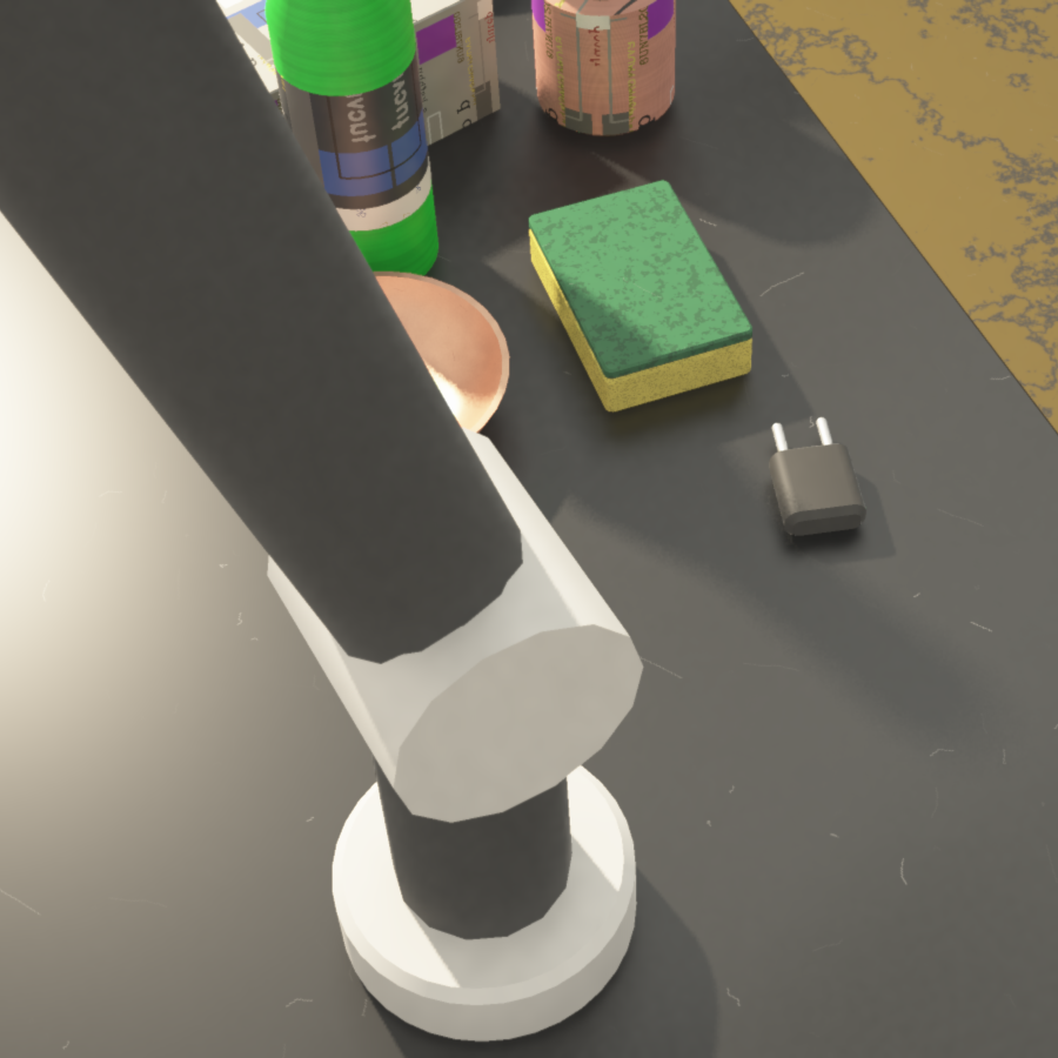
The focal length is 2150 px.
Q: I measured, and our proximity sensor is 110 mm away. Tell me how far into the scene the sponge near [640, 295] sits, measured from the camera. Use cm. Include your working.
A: Actual size ≈ 7.2 cm
Edge pixels: (566, 330), (712, 257)
Size in pixels = √((712 - 566)² + (330 - 257)²) = 163 px
Distance from the camera = focal length × actual size / size in pixels = 2150 × 7.2 / 163 = 95.0 cm
